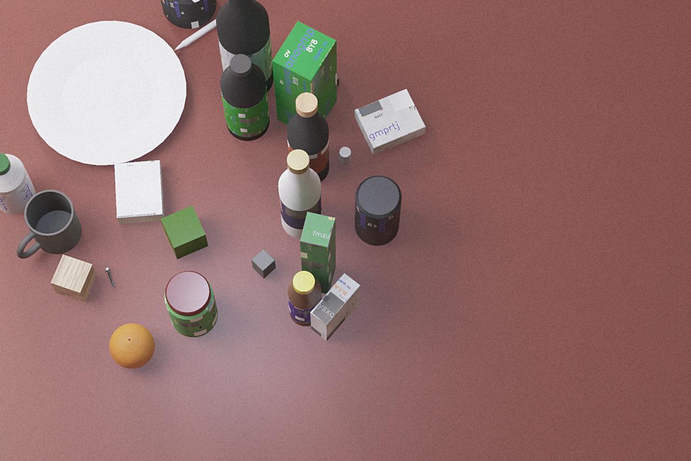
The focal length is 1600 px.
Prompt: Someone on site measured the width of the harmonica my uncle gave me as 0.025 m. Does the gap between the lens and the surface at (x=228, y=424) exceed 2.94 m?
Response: No

